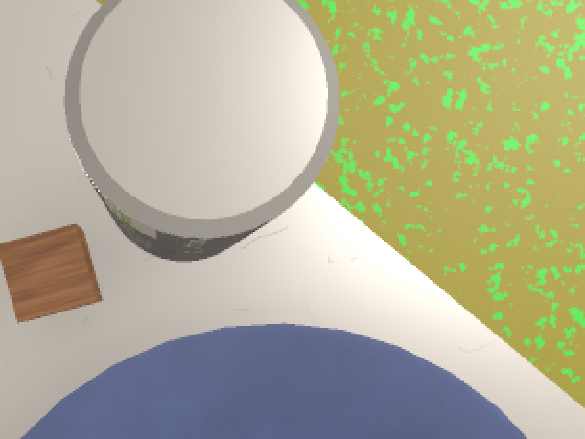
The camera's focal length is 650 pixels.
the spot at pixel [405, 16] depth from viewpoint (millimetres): 302
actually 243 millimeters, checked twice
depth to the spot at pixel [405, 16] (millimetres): 243
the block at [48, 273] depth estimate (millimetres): 186
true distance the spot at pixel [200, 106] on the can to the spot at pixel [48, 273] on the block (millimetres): 91
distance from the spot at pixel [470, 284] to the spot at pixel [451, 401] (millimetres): 42
